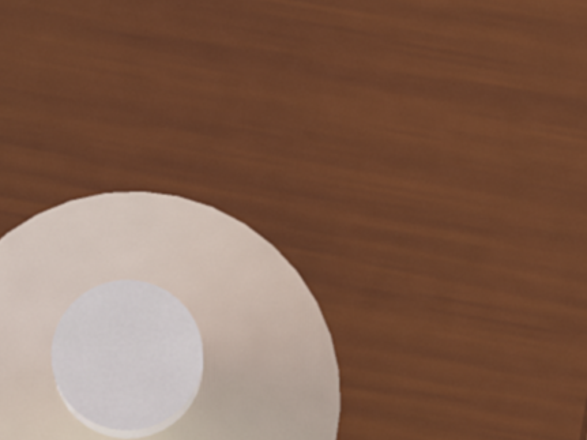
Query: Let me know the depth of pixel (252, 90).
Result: approximately 56 inches
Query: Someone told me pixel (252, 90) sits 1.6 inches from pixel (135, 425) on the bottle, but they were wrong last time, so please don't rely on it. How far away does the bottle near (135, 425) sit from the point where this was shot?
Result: approximately 43.2 inches
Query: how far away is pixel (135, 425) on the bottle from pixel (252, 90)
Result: approximately 13.1 inches
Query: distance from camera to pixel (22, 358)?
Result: approximately 44.7 inches
